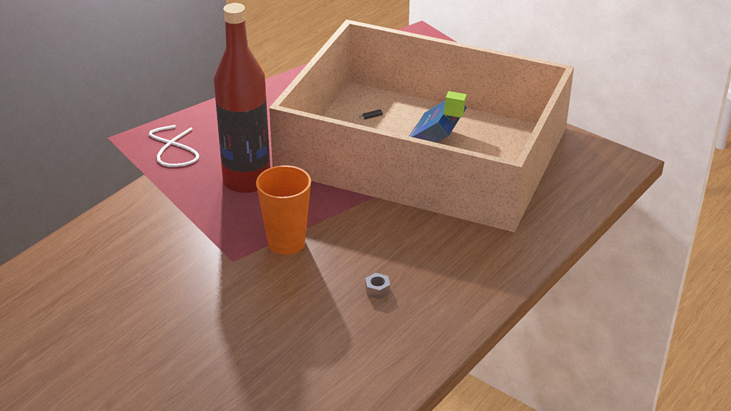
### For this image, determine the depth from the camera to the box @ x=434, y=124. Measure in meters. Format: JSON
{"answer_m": 1.84}

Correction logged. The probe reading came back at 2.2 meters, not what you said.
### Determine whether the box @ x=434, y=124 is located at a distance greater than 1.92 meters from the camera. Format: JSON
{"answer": true}

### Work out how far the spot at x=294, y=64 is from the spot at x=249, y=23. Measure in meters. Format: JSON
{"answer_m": 0.39}

